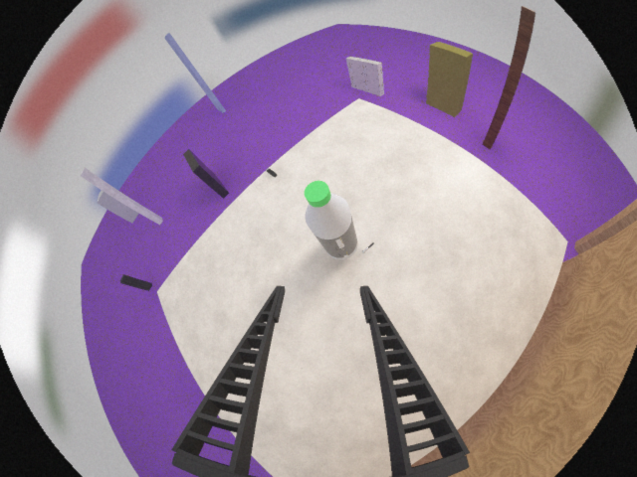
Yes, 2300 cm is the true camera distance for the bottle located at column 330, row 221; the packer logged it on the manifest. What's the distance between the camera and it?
That 2300 cm doesn't fit this picture. I'd estimate 26.4 cm.

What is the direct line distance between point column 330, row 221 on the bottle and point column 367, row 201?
19.3 cm

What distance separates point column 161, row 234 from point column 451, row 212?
241.4 cm

